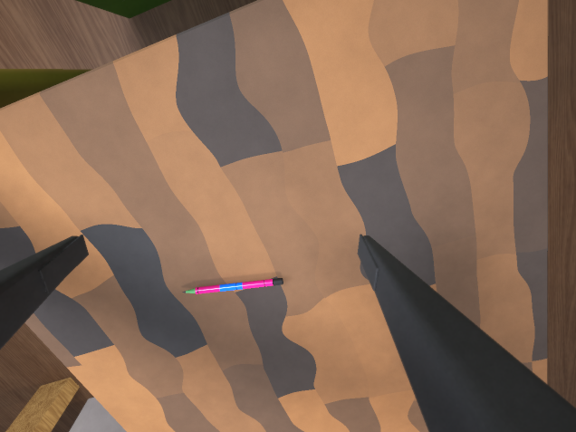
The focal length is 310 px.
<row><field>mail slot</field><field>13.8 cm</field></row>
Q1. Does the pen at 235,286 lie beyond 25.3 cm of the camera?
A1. Yes.

